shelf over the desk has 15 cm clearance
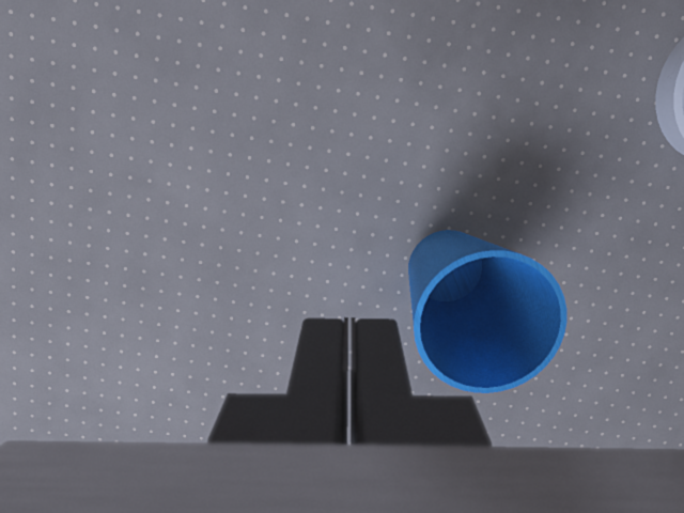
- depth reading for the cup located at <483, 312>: 30.6 cm
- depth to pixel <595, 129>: 30.9 cm
